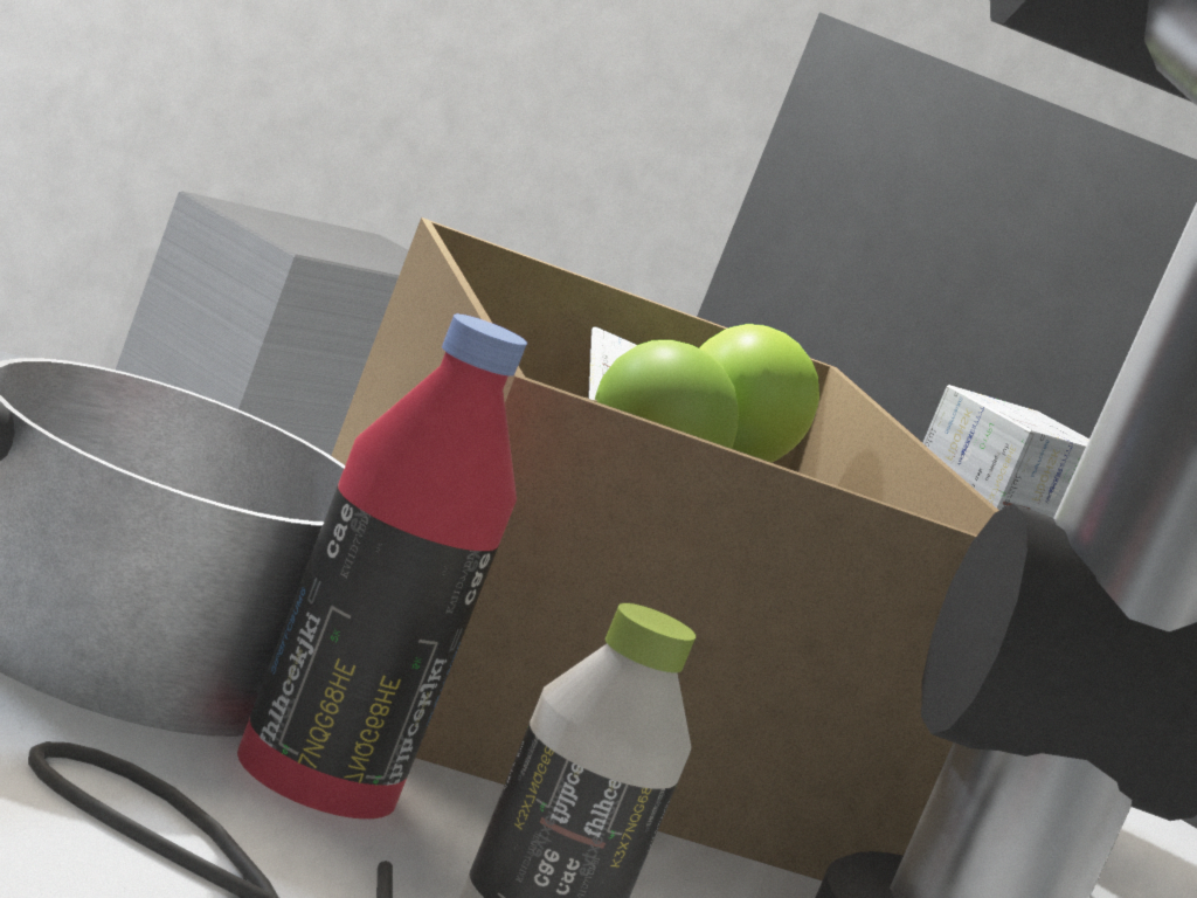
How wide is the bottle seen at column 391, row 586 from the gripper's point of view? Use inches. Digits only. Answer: 2.6
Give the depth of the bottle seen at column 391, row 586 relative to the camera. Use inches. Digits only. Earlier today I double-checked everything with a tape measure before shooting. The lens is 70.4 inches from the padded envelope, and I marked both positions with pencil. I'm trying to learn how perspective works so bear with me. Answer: 36.4
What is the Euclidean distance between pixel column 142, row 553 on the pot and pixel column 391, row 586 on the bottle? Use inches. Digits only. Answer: 3.9
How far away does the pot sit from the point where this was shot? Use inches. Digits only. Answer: 36.8
